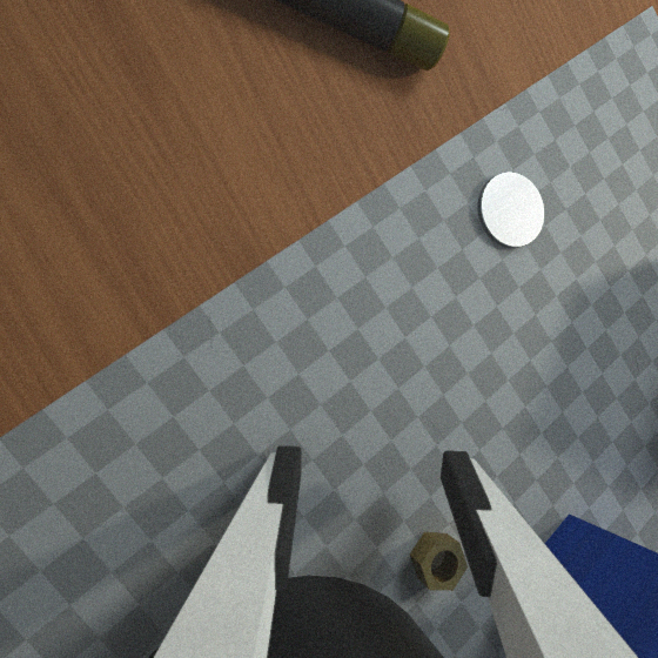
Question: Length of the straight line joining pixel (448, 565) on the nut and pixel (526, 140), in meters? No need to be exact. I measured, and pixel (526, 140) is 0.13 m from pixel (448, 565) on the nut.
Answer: 0.13 m.

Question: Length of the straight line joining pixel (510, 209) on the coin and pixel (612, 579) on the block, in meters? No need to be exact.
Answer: 0.1 m.

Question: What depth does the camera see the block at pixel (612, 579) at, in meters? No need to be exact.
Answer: 0.11 m.

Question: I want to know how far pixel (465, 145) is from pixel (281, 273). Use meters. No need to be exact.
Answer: 0.07 m.

